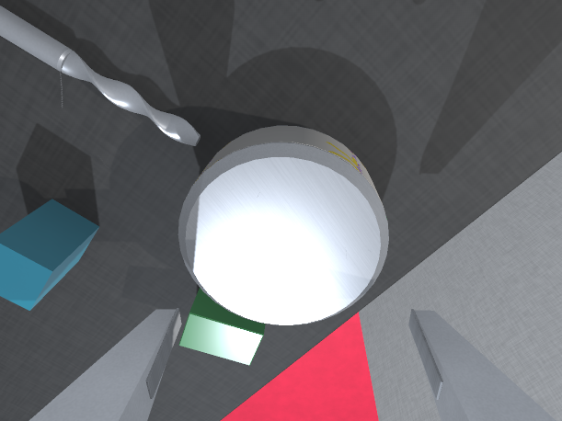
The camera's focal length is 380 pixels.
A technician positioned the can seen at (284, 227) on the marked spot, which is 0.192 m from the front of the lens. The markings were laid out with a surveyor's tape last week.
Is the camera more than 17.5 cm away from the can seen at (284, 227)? yes
